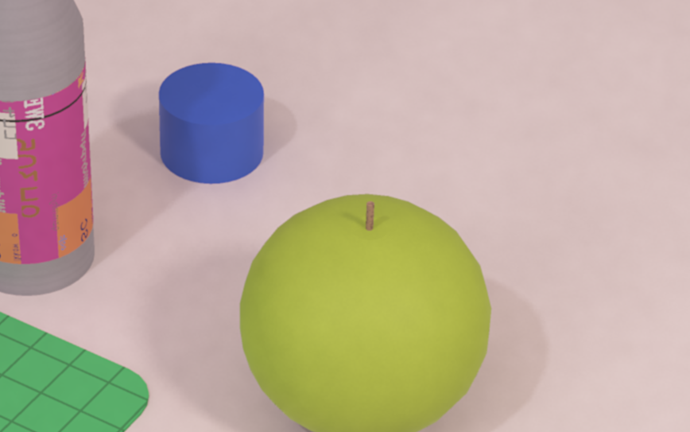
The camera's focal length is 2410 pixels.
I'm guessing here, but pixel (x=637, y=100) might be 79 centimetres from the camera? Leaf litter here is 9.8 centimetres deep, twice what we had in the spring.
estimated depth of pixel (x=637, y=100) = 97 centimetres
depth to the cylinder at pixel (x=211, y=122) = 90 centimetres
